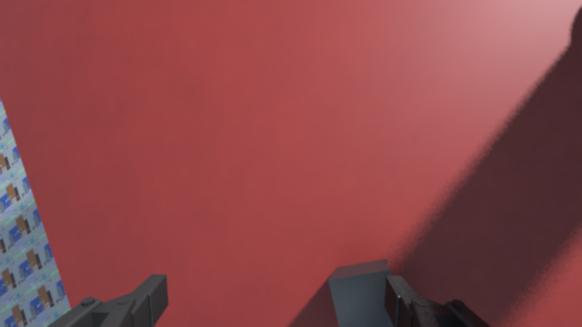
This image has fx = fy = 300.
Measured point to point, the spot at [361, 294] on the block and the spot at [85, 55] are 40 cm apart.
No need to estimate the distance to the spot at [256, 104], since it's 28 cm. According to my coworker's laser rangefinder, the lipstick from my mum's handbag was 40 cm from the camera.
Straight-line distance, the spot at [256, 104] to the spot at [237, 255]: 14 cm.
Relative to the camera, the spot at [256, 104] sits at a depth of 28 cm.
